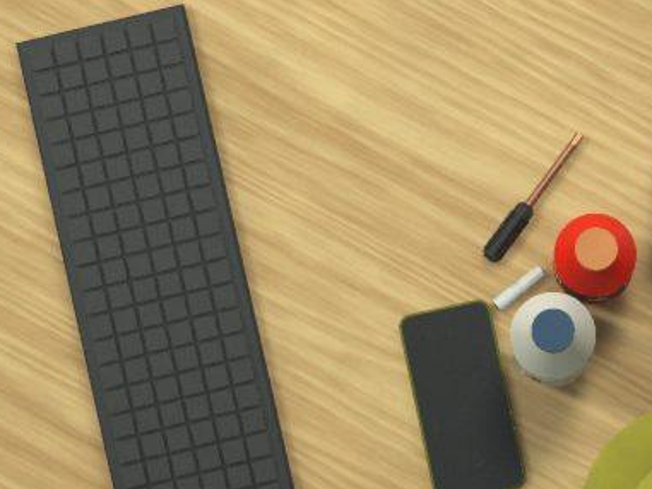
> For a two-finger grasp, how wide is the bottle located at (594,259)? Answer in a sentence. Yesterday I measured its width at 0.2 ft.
The physical width of the bottle located at (594,259) comes out to 0.2 ft.
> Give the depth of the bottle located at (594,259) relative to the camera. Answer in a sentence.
The distance between the lens and the bottle located at (594,259) is 5.8 ft.
